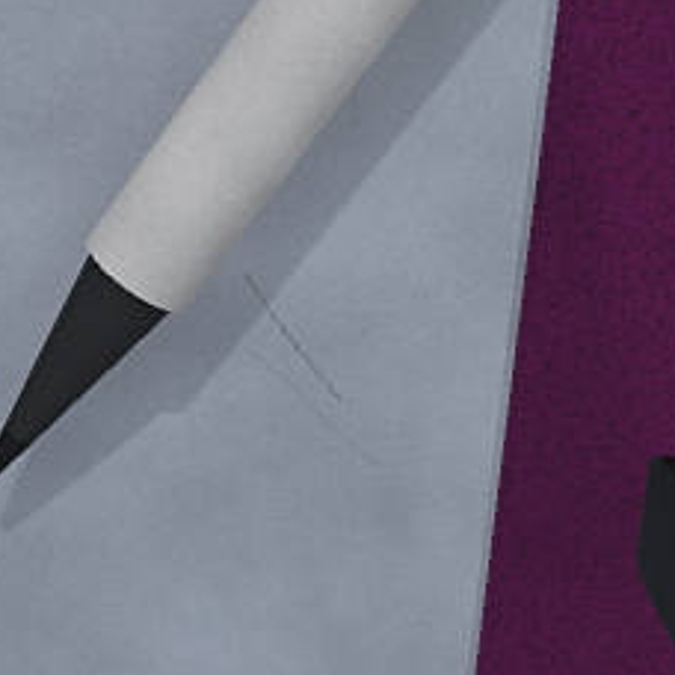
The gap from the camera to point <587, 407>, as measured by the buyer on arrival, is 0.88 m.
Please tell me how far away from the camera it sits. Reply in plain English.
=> Using the given value, 0.88 m.
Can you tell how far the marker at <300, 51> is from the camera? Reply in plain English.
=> The camera is 0.127 m from the marker at <300, 51>.
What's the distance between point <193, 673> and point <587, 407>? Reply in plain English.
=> It comes to 0.733 m.
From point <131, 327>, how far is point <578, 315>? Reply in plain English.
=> It comes to 0.737 m.
